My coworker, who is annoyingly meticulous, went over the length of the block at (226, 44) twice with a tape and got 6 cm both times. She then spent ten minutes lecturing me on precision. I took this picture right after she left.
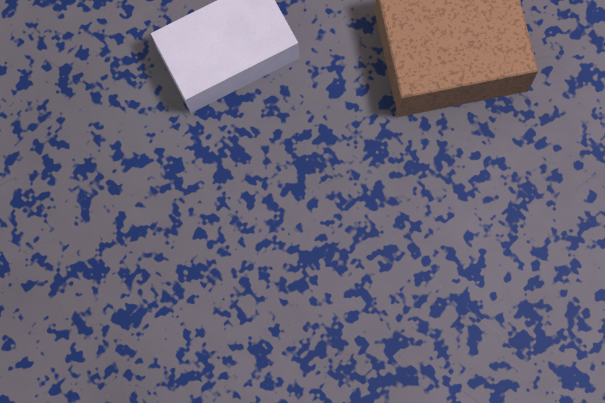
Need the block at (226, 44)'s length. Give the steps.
True span = 6.0 cm (as stated)
No estimate is needed, so the answer is 6.0 cm.
